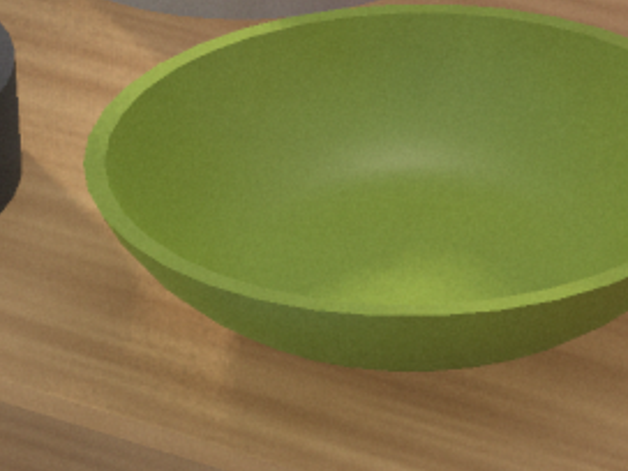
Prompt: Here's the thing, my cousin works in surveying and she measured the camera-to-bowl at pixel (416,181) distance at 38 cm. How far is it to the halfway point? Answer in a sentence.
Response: It works out to 19 cm.

